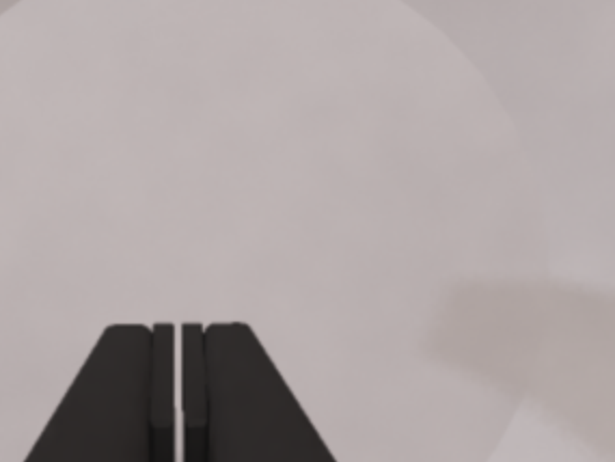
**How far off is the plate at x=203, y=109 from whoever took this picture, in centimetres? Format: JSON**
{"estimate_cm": 11.5}

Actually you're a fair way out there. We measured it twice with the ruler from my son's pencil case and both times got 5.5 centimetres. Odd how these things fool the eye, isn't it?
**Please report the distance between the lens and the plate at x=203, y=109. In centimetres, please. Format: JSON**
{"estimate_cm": 5.5}

